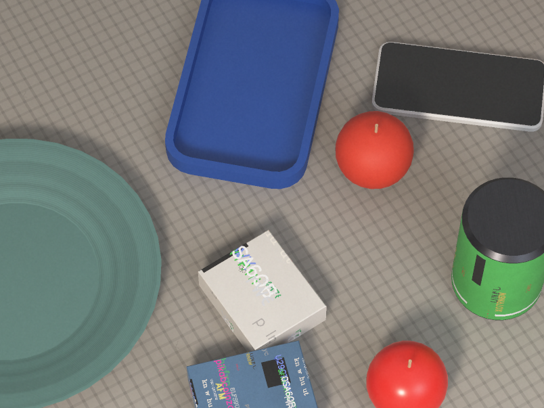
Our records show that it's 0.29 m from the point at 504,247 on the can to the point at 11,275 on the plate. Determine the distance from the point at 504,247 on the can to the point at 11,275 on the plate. 0.29 m.
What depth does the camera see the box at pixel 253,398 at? 1.04 m.
